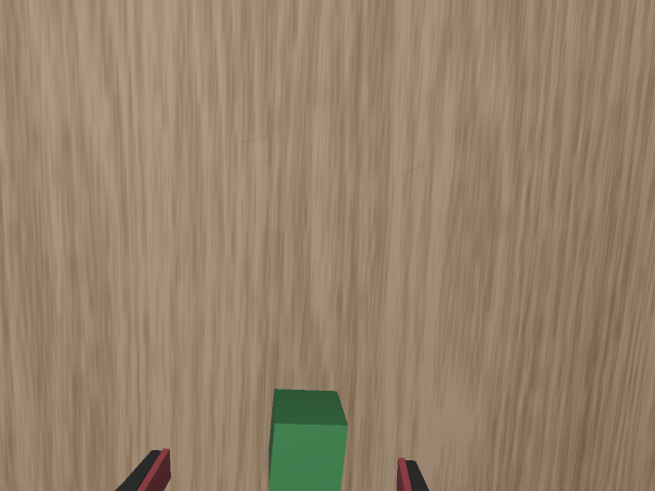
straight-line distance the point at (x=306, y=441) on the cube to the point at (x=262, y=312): 0.068 m
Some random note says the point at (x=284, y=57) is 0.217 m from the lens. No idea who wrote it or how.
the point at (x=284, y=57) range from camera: 0.219 m
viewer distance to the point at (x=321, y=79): 0.223 m
